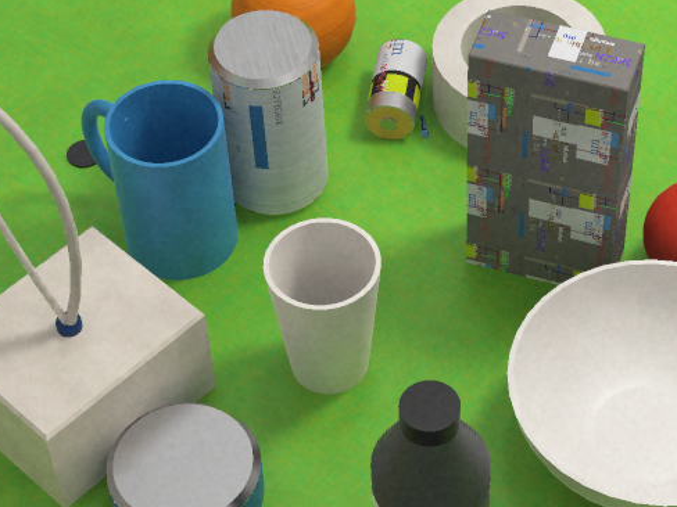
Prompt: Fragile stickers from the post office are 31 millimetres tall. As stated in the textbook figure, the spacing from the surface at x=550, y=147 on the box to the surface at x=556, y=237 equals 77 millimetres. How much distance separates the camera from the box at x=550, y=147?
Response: 1114 millimetres

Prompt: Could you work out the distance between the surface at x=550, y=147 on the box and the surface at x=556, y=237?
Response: 77 millimetres

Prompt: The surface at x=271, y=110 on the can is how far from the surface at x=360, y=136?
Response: 130 millimetres

